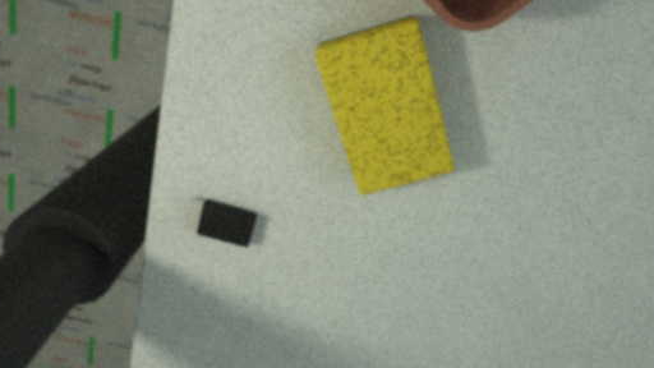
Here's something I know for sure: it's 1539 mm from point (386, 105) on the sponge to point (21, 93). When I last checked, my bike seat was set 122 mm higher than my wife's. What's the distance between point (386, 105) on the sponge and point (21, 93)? 1539 mm.
